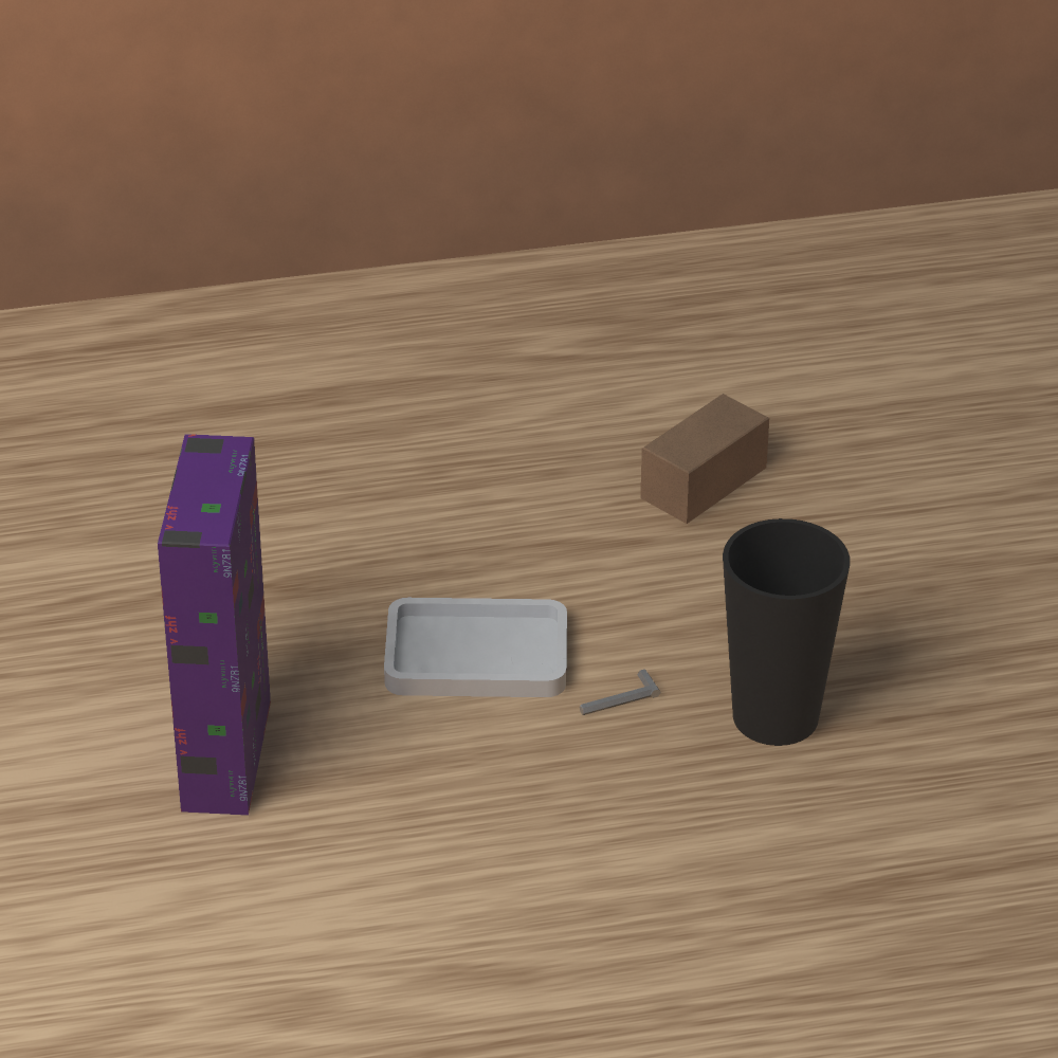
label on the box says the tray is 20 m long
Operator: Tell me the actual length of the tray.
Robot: Roughly 0.1 m. The 20 m figure must have the wrong number or unit.
